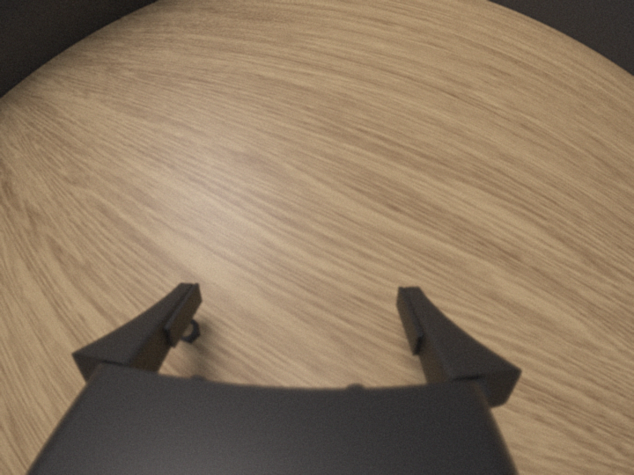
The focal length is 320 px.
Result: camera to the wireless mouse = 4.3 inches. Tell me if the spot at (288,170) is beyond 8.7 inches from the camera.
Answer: no
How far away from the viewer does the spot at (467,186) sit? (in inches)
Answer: approximately 6.5 inches
